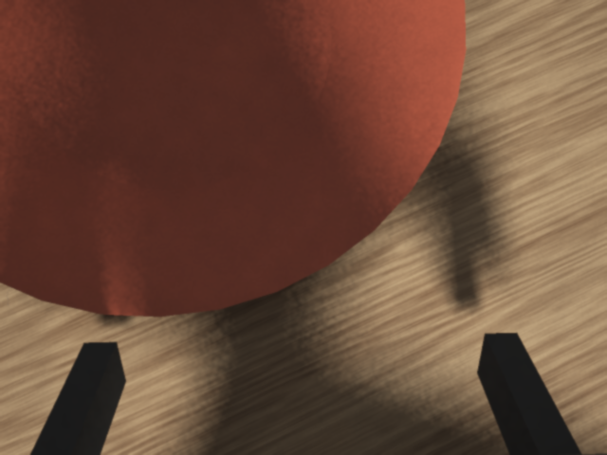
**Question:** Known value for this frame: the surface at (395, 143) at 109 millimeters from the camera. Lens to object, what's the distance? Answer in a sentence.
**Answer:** The depth is 109 millimeters.

